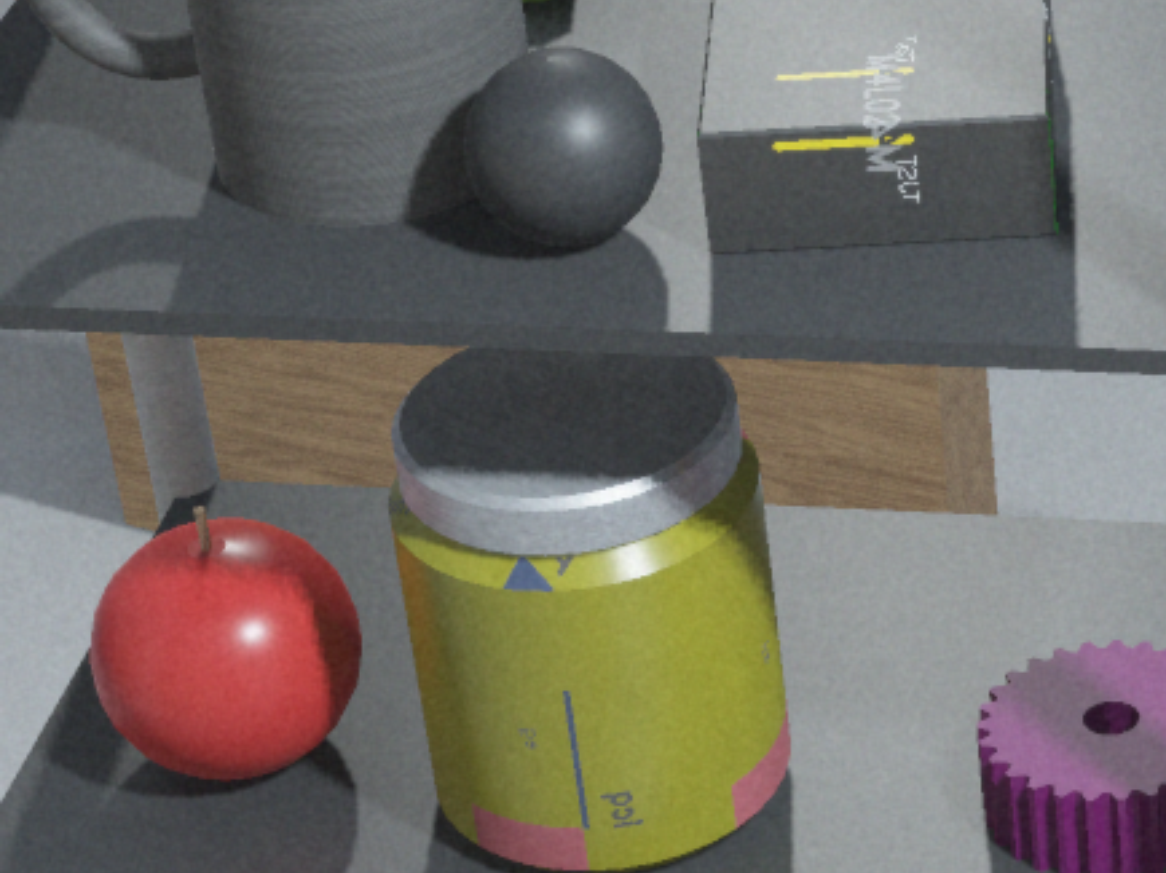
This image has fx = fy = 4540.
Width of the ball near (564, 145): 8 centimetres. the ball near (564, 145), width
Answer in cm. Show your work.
Real span ≈ 8.0 cm, as given
No estimate is needed, so the answer is 8.0 cm.
